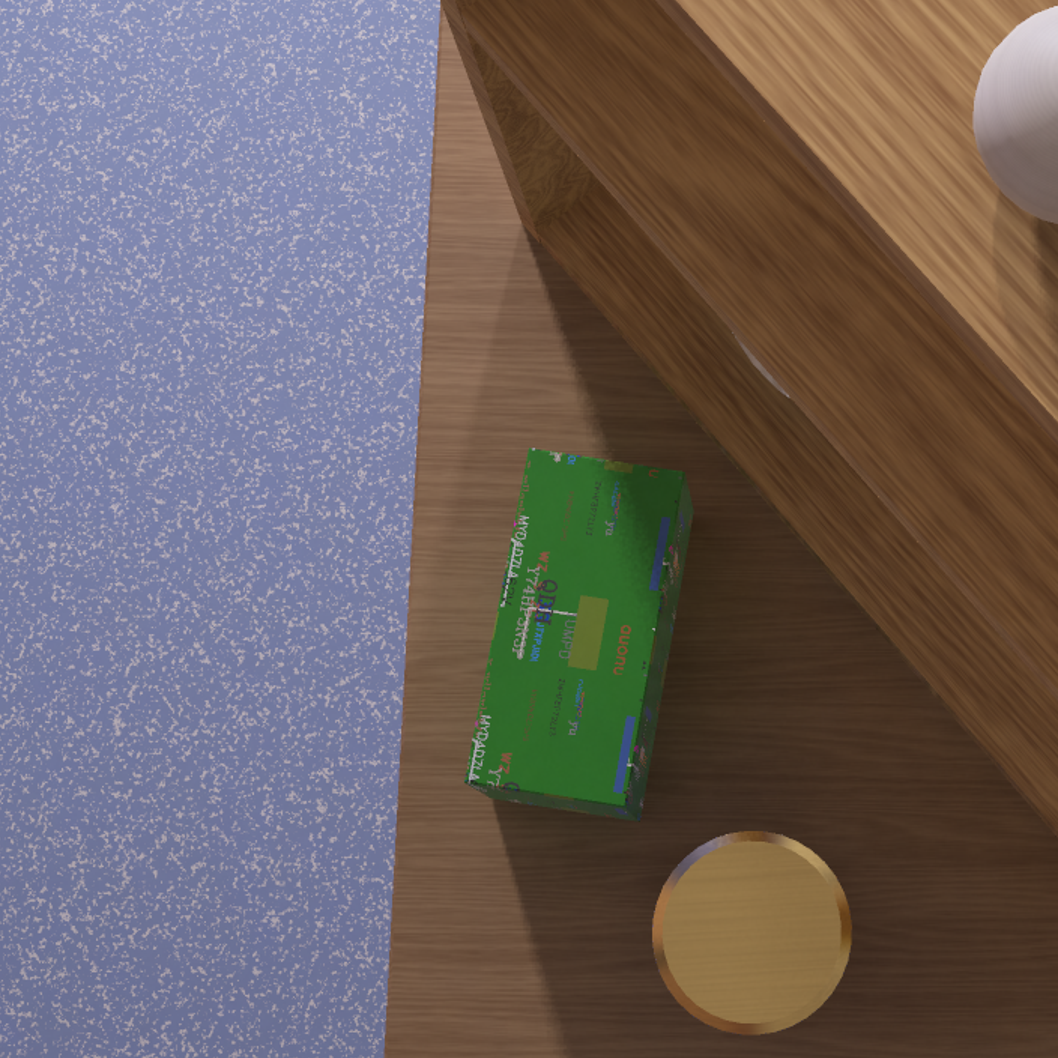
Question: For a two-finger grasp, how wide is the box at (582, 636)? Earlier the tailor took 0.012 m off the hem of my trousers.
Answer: ~0.07 m.

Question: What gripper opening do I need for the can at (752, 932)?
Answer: ~0.07 m.

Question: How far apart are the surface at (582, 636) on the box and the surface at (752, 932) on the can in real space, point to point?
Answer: ~0.14 m.

